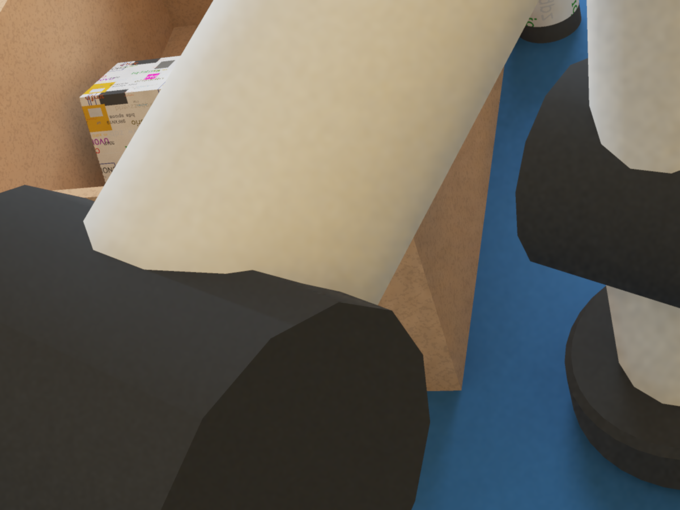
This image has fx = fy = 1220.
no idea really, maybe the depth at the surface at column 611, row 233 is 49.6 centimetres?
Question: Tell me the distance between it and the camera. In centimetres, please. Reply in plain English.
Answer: The depth is 52.9 centimetres.

